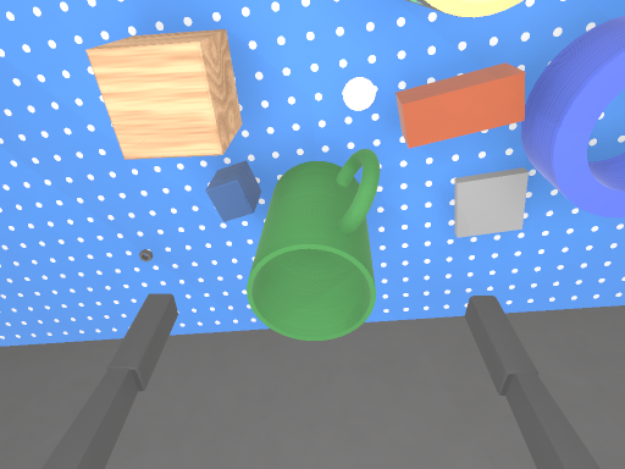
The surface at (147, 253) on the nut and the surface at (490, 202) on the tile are 28.6 centimeters apart.
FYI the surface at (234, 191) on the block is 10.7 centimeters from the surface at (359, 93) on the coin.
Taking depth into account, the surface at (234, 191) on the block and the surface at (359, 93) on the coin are 10.7 centimeters apart.
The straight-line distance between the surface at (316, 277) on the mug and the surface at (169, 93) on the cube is 15.5 centimeters.
